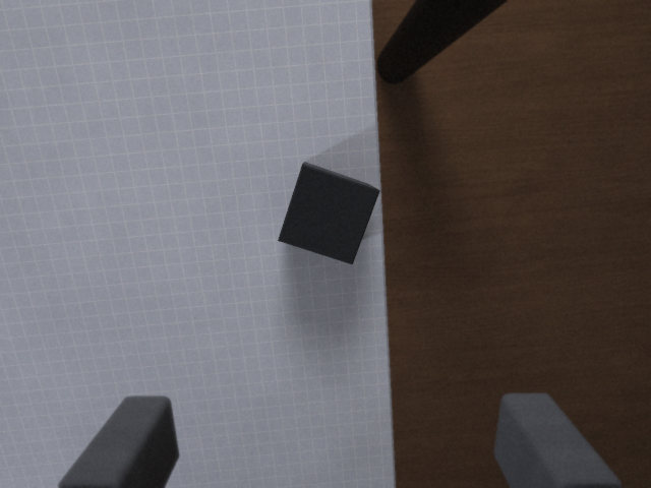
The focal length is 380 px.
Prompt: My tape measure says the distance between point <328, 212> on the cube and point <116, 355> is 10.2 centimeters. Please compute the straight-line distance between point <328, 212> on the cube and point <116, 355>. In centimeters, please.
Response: 10.2 cm

